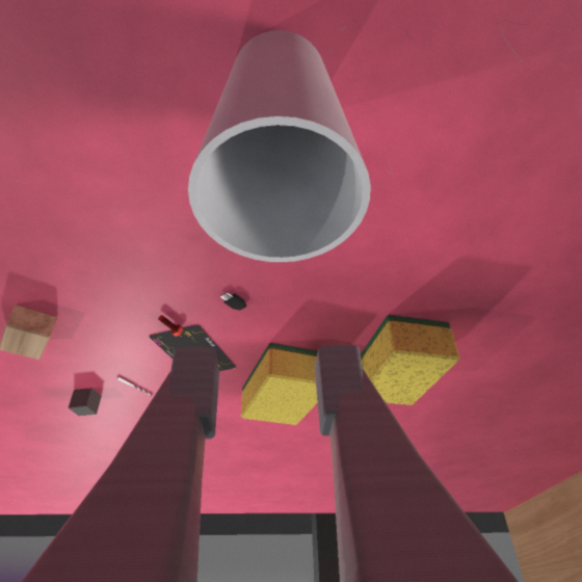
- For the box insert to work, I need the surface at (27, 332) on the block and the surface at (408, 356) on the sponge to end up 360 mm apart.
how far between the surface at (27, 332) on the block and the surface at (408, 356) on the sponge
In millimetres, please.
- 325 mm.
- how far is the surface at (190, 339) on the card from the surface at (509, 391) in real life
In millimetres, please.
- 380 mm.
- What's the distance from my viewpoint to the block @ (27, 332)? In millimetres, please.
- 371 mm.
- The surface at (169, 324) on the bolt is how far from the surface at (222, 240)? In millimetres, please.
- 228 mm.
